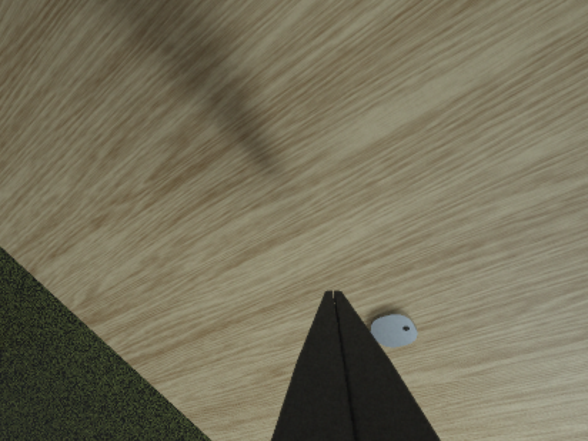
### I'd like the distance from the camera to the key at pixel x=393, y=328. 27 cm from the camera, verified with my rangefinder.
27 cm.

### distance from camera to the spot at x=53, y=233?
31.5 cm.

